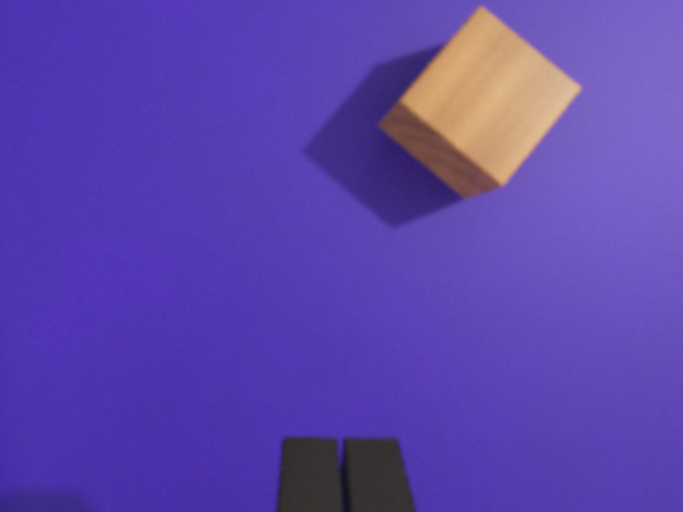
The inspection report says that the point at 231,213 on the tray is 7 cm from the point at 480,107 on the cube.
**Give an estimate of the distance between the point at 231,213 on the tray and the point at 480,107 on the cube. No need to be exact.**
7 cm.

